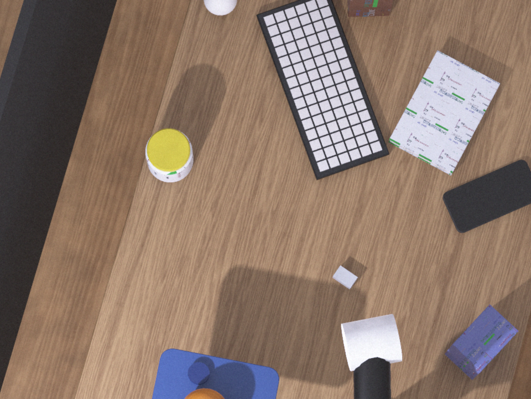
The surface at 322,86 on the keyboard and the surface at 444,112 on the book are 0.21 m apart.
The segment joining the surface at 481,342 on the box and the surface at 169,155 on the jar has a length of 0.6 m.
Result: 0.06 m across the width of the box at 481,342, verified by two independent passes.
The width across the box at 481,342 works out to 0.06 m.
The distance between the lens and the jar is 3.8 m.
